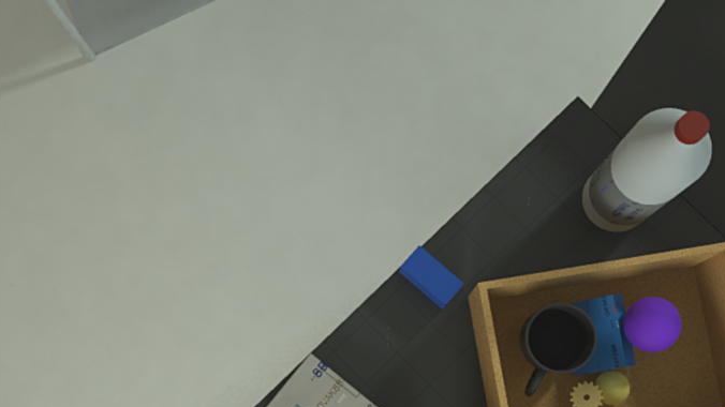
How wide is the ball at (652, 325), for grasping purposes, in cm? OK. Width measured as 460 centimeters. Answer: About 6 centimeters, going by the photo. Is 460 centimeters a typo?
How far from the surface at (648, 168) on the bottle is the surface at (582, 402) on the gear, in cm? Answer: About 31 centimeters.
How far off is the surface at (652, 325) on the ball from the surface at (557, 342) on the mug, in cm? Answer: Around 12 centimeters.
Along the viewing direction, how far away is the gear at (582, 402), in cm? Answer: The gear at (582, 402) sits about 122 centimeters away.
